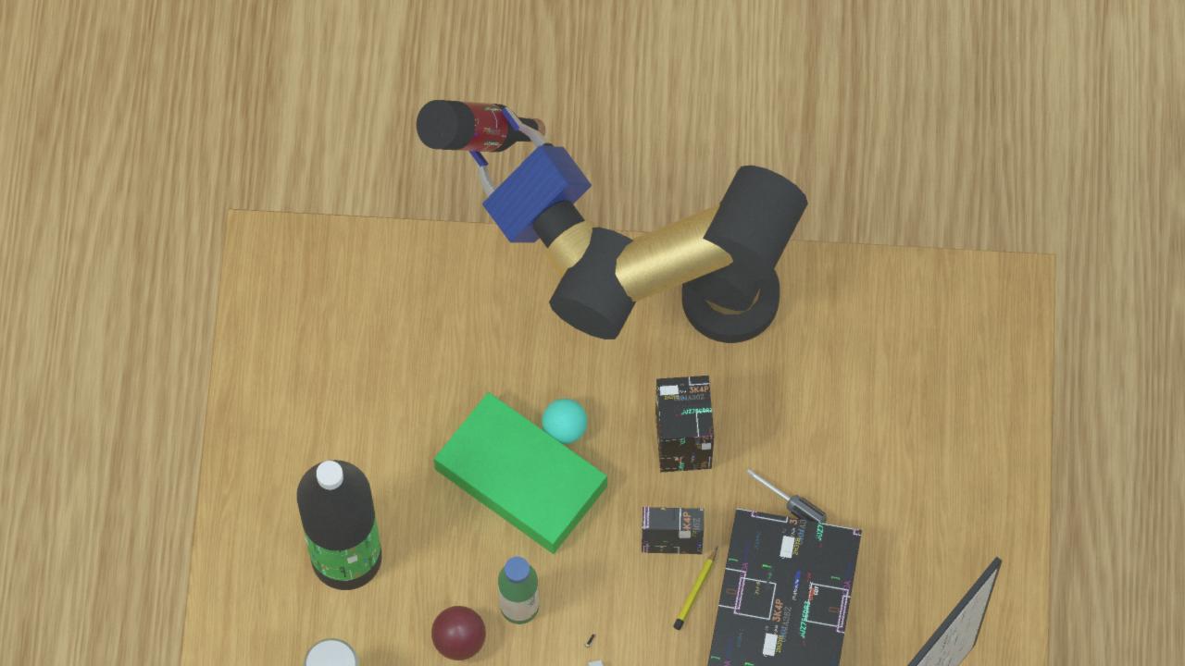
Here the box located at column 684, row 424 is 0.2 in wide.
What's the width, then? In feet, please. 0.2 in can't be right. It looks like about 0.2ft.
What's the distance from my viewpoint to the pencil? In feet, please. approximately 15.2ft
